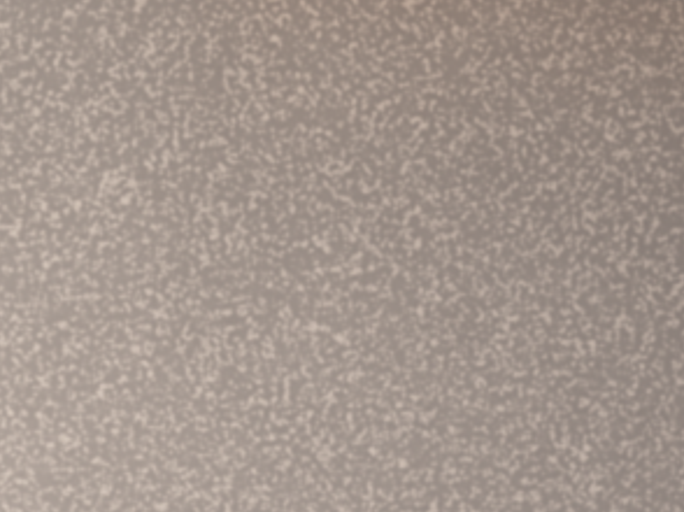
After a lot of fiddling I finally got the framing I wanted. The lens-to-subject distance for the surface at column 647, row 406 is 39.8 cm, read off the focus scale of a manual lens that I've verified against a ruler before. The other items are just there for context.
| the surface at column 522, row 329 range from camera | 38.6 cm |
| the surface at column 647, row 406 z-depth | 39.8 cm |
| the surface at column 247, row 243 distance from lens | 37 cm |
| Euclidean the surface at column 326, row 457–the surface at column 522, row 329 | 11.4 cm |
